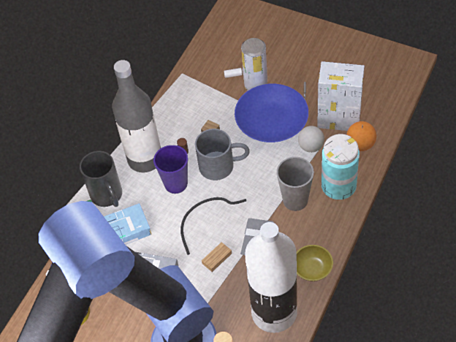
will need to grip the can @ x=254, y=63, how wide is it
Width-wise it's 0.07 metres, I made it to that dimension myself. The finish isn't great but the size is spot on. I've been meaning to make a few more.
0.07 metres

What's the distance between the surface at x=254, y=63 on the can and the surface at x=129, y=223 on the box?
approx. 0.61 metres

